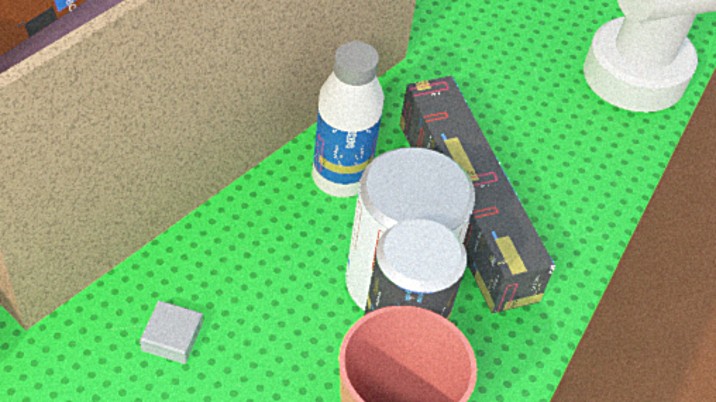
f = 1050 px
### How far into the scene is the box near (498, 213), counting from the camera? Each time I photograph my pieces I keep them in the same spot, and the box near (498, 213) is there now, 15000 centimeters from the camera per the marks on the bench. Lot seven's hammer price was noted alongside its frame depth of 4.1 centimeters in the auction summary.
About 74.4 centimeters, going by the photo. Is 15000 centimeters a typo?

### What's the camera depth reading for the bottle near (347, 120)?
About 74.3 centimeters

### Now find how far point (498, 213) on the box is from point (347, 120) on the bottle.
About 12.5 centimeters

